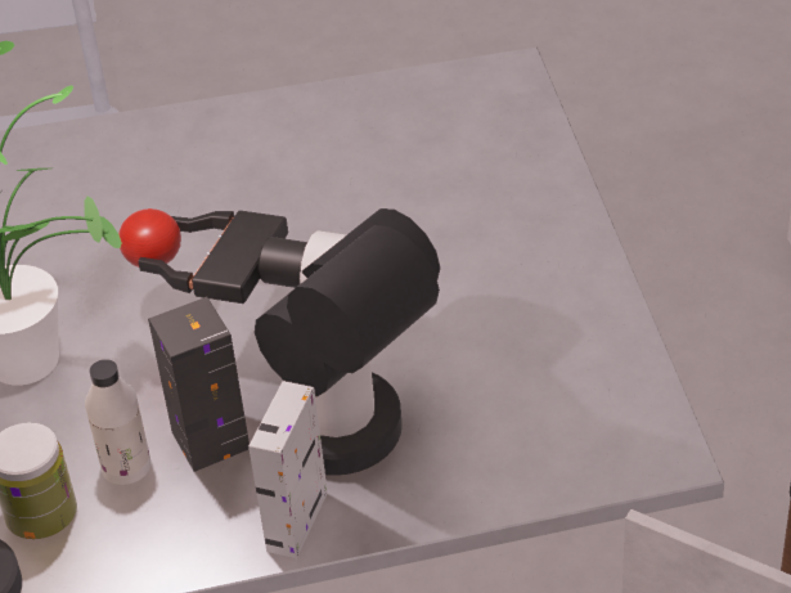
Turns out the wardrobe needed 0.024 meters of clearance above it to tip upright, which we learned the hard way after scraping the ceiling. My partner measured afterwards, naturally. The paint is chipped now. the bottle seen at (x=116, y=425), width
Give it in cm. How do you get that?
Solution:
Distance: about 198.9 cm
Endpoints: (90, 428), (140, 415)
Size in pixels = sqrt((140 - 90)^2 + (428 - 415)^2) = 52 px
Focal length: about 1810 px
Actual size = distance * size in pixels / focal length = 198.9 * 52 / 1810 = 5.7 cm
